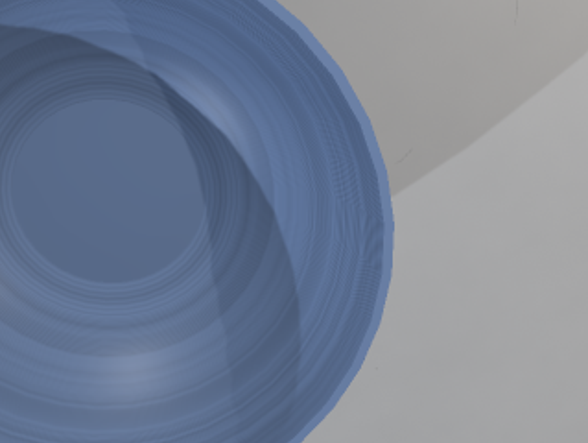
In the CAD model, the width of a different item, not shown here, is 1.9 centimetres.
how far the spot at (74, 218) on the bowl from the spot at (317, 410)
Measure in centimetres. 11.9
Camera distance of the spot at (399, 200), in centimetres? 27.5
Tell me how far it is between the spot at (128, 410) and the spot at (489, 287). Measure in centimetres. 16
